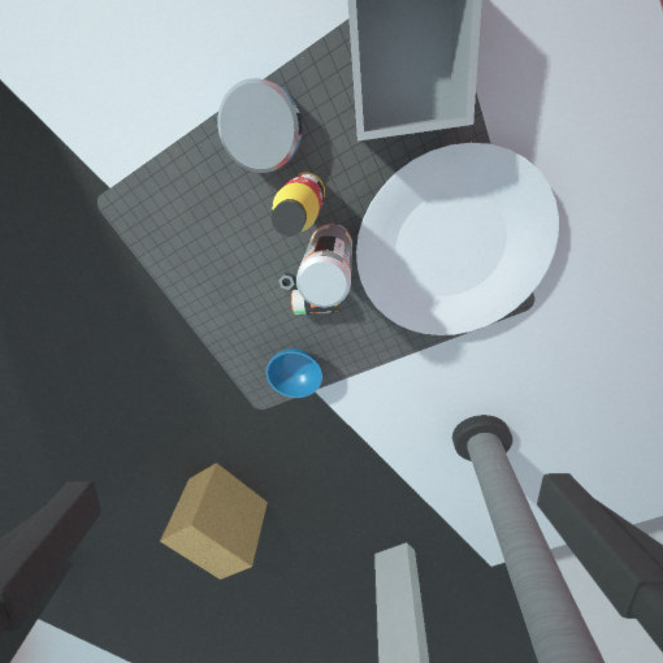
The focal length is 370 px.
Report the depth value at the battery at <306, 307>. approx. 485 millimetres
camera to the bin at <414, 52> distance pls approx. 374 millimetres
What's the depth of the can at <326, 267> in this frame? approx. 350 millimetres
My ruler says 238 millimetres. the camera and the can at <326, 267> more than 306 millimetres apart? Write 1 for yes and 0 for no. 0
